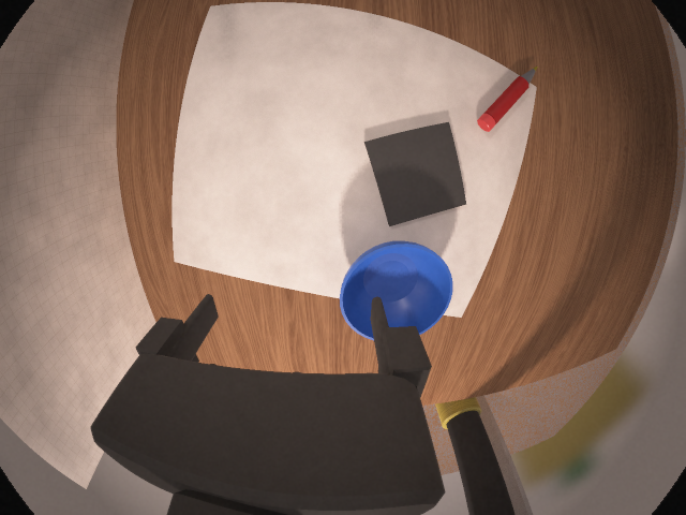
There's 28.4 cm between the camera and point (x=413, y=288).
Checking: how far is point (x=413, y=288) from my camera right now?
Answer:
28.4 cm
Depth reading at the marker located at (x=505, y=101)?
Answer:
18.5 cm
